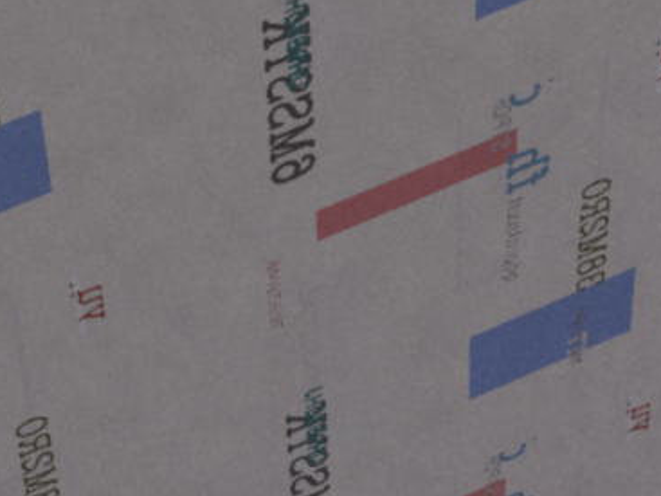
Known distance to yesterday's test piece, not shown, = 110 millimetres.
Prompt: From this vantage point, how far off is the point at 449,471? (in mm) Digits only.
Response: 329

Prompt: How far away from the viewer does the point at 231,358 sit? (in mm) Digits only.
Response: 297

